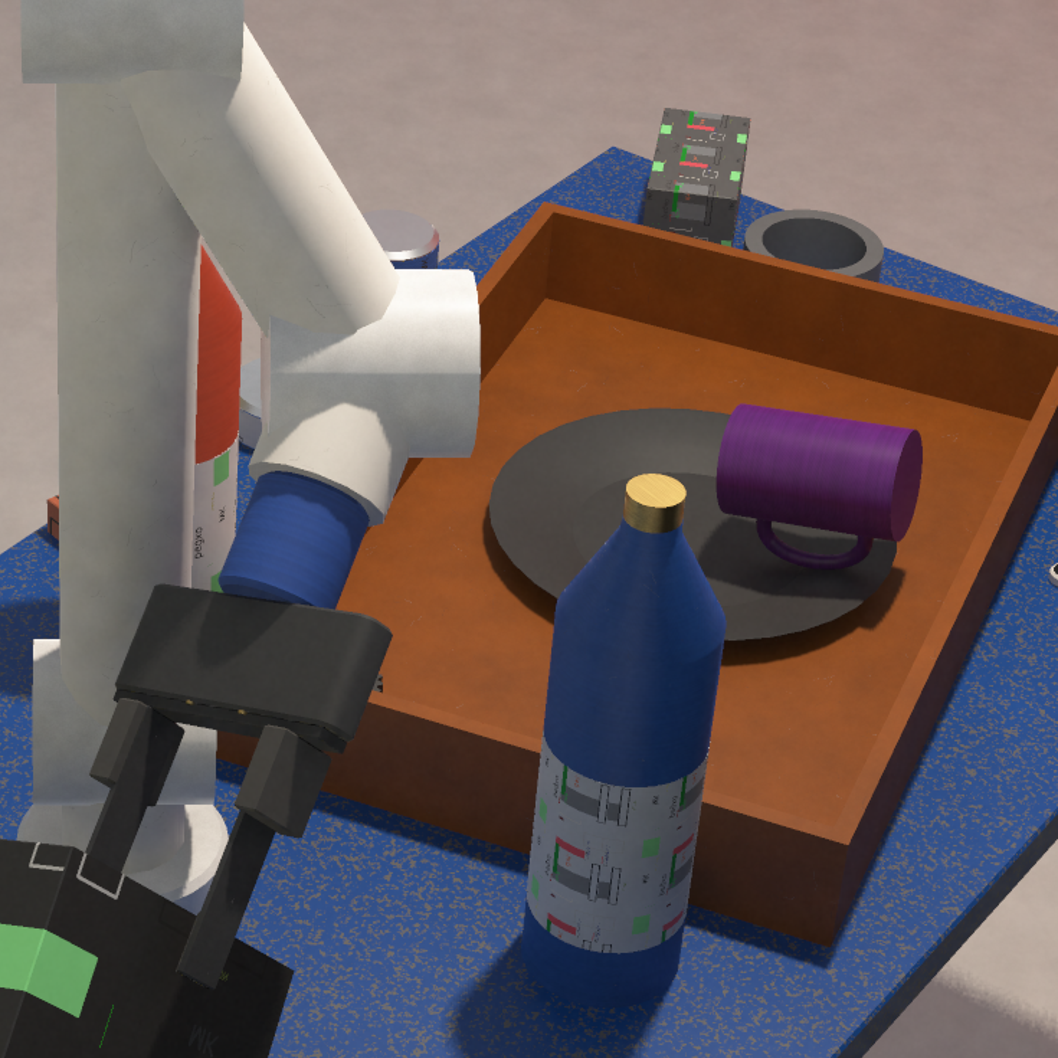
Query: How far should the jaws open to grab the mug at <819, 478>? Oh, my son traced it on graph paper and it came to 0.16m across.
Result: 0.16m
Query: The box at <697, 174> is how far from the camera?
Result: 3.08m
